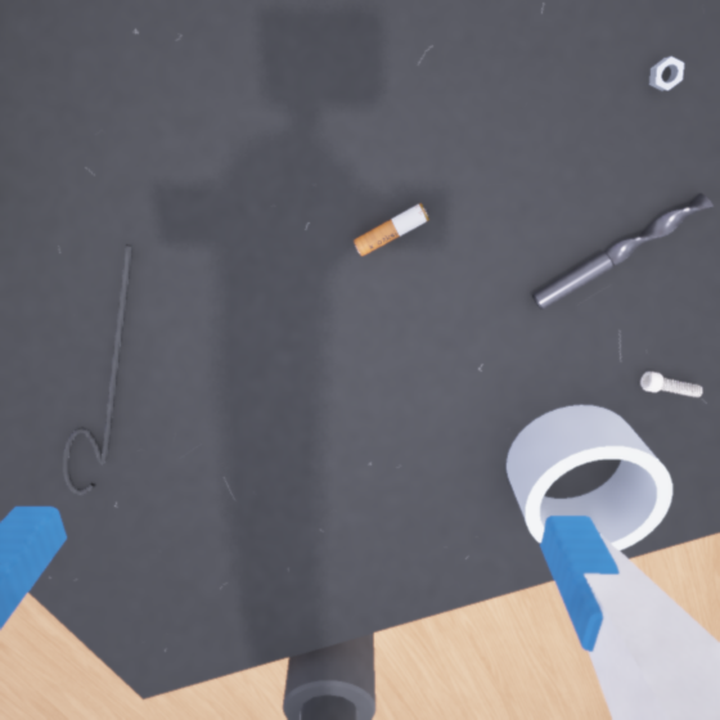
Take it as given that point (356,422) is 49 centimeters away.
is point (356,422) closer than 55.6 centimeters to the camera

Yes

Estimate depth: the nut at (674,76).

About 35.4 centimeters

